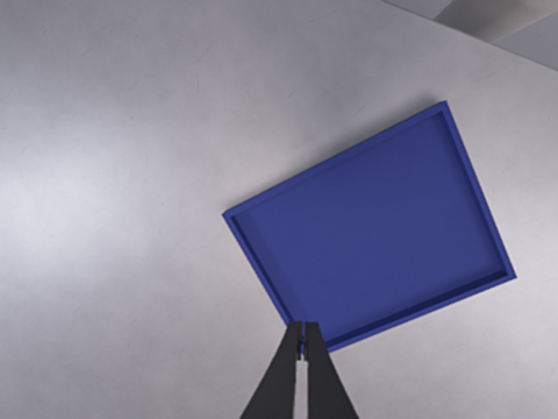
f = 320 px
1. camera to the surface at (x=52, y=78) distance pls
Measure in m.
0.34
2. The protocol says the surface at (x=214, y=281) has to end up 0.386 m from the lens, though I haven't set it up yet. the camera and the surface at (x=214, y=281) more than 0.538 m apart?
Nope
